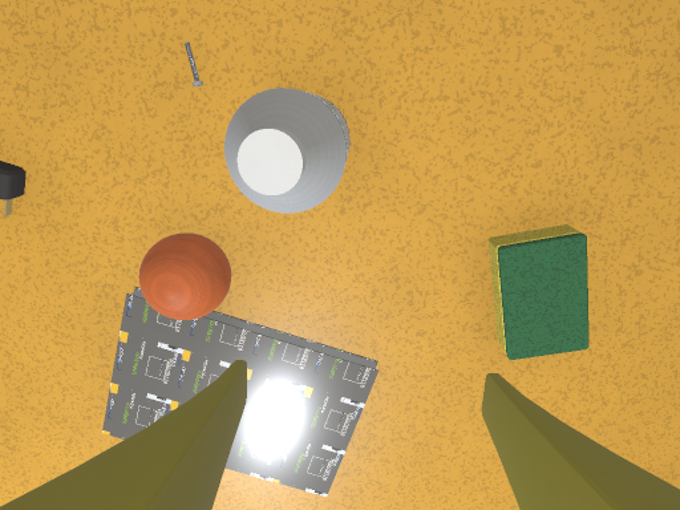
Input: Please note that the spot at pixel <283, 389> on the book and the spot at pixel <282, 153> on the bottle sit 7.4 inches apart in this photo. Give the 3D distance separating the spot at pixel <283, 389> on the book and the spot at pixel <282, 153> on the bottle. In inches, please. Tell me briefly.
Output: I get 7.4 inches.
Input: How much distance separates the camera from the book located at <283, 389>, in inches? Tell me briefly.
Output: The camera is 11.3 inches from the book located at <283, 389>.
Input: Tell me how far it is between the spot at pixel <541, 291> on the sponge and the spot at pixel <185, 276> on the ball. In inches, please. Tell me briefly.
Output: 7.7 inches
